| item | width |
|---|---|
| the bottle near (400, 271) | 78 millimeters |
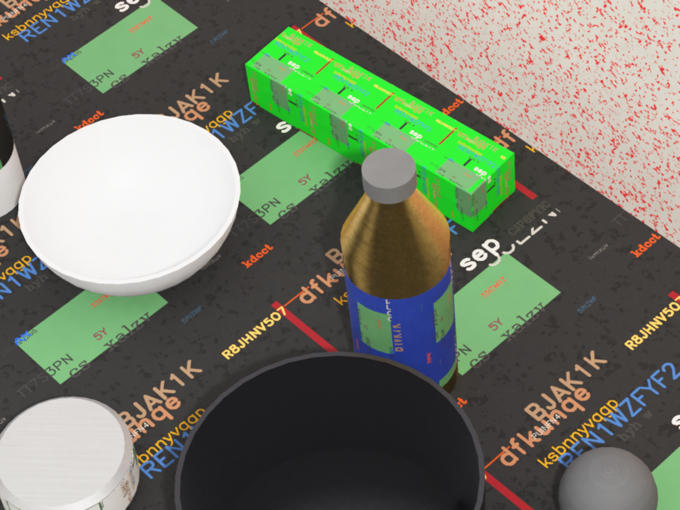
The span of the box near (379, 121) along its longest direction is 258 millimeters.
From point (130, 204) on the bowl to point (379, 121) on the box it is 225 millimeters.
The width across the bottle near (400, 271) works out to 78 millimeters.
